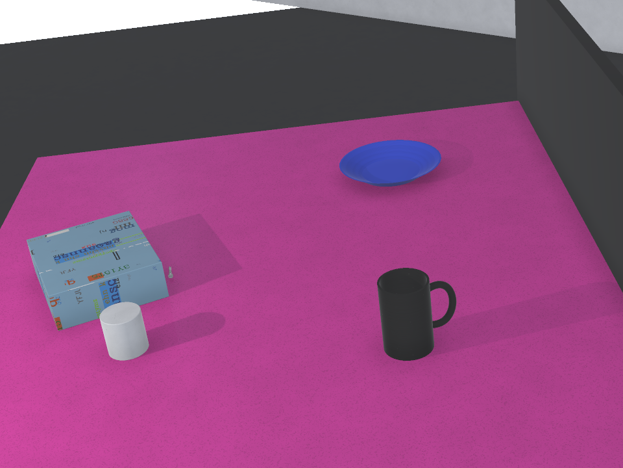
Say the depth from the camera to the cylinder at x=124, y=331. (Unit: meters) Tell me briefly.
The cylinder at x=124, y=331 sits about 1.42m away.
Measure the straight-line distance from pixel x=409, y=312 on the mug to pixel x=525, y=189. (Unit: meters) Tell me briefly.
Just about 0.52m.
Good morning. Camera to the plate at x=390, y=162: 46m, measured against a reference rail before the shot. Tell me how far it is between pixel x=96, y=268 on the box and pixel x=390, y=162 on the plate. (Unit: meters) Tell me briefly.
Around 0.61m.
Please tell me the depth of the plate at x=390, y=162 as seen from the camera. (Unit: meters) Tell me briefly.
About 1.9m, going by the photo. Is 46m a typo?
